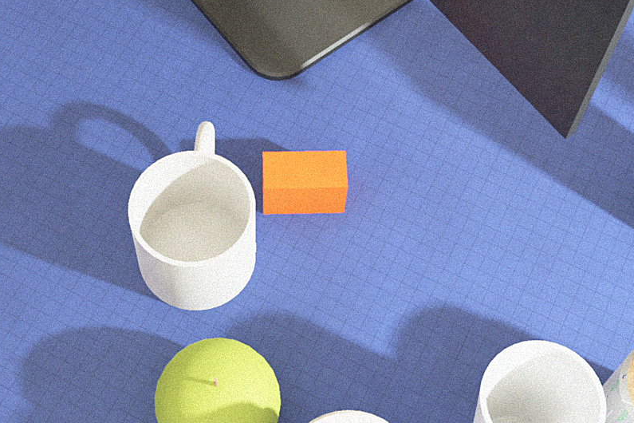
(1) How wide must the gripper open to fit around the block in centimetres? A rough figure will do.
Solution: Around 6cm
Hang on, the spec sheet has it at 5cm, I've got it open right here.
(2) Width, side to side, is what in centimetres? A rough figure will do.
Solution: 5cm
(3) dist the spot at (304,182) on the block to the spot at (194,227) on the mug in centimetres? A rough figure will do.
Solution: Around 8cm
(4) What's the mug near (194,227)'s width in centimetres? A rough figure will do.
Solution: Around 8cm
